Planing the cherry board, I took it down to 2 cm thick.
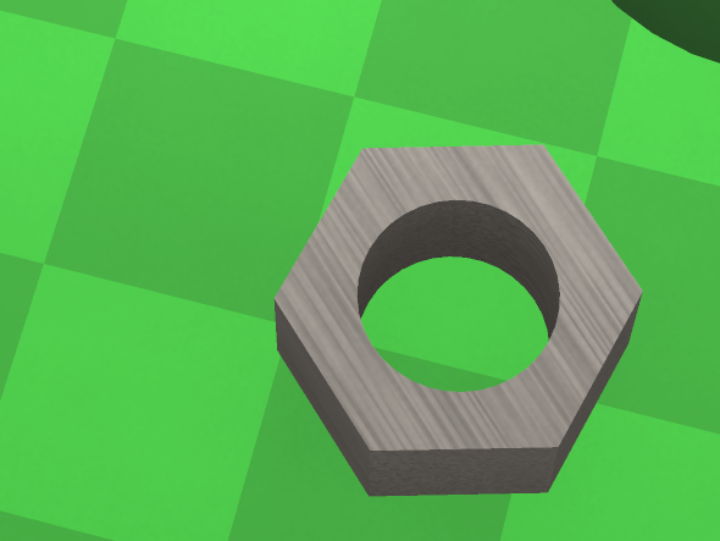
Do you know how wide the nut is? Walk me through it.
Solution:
Distance from the camera ≈ 37.9 cm
Endpoints: (276, 324), (635, 316)
Span in pixels = sqrt((635 - 276)^2 + (324 - 316)^2) = 359 px
Focal length ≈ 3150 px
True span = distance from the camera * span in pixels / focal length = 37.9 * 359 / 3150 = 4.3 cm
